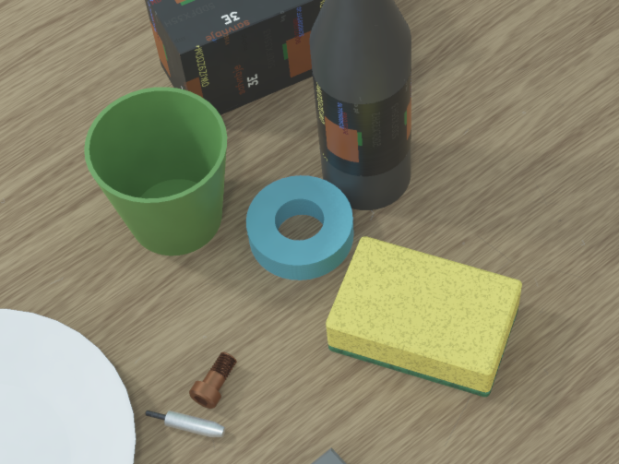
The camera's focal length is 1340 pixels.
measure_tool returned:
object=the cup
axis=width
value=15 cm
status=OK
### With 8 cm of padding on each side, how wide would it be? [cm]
31

